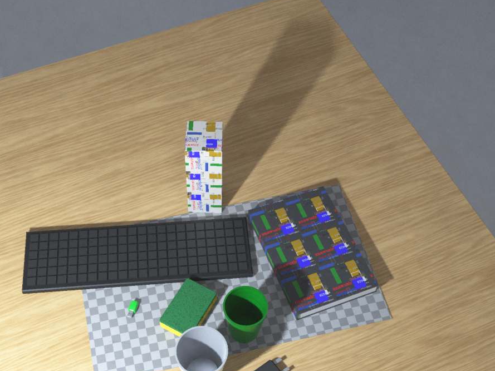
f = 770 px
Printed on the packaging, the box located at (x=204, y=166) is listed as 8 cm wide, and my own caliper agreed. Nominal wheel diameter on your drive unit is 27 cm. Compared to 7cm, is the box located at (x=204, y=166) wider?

Yep.

